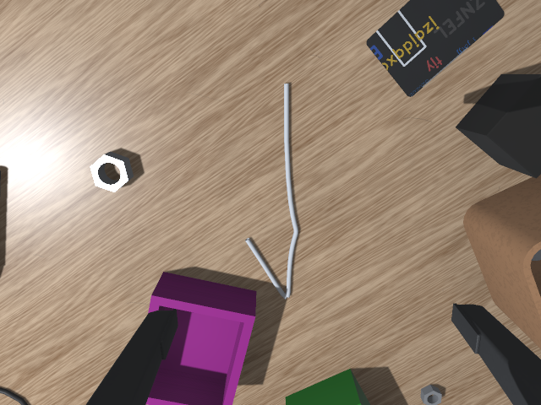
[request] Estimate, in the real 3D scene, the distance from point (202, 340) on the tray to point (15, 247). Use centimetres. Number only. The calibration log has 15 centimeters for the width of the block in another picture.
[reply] 17.4
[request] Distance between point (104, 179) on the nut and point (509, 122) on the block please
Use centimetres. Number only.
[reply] 28.9
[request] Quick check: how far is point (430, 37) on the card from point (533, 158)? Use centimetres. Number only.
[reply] 11
